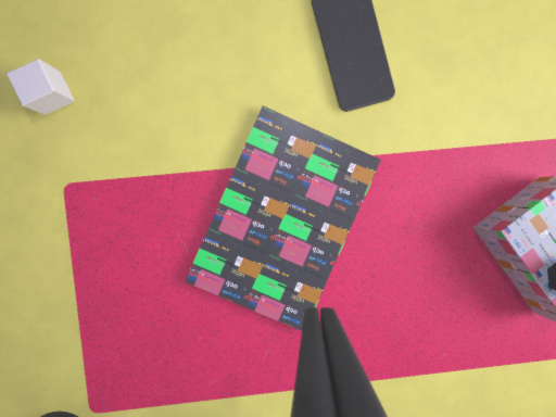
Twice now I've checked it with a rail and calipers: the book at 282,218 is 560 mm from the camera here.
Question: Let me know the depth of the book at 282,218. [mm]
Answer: 560 mm.

